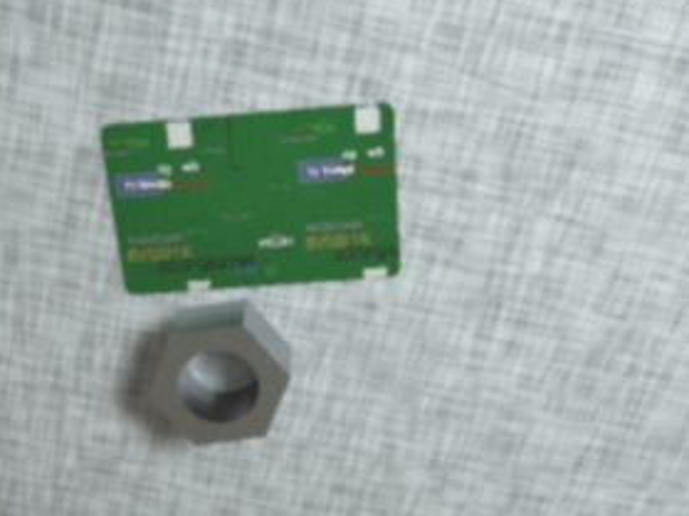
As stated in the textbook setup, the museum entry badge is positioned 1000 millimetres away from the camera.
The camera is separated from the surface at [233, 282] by 286 millimetres.
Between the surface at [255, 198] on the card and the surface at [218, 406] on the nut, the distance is 67 millimetres.
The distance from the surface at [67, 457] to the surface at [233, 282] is 87 millimetres.
